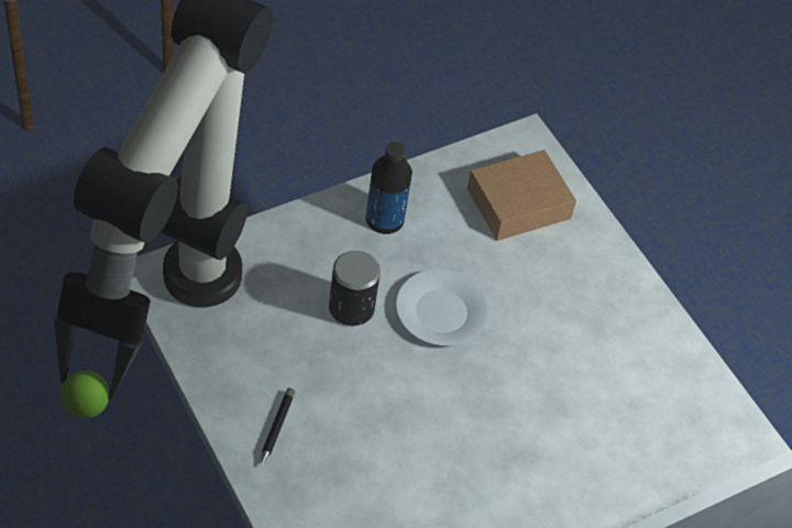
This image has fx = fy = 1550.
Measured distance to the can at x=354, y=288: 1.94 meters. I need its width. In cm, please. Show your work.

Distance ≈ 194.0 cm (from the question)
Edges: (331, 286), (376, 291)
Size in pixels = √((376 - 331)² + (291 - 286)²) = 45 px
Physical size = distance · size in pixels / focal length = 194.0 · 45 / 1550 = 5.6 cm
